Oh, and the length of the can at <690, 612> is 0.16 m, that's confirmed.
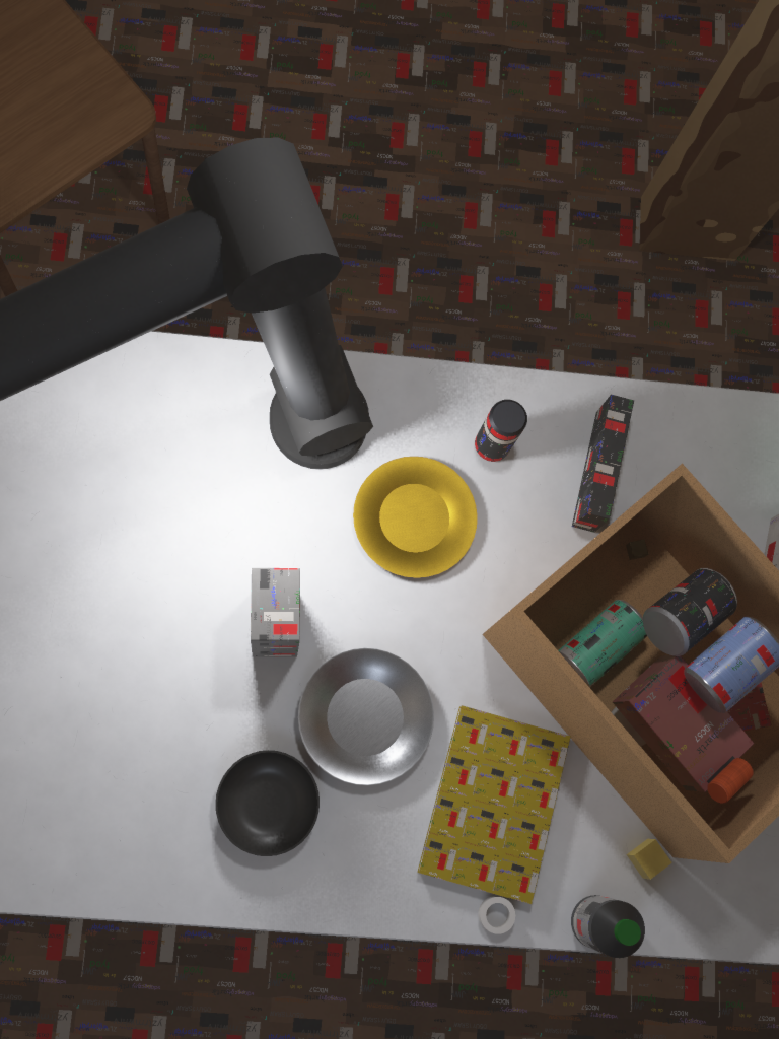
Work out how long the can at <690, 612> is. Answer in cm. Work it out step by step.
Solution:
Physical size = 16.0 cm (given)
No estimate is needed, so the answer is 16.0 cm.
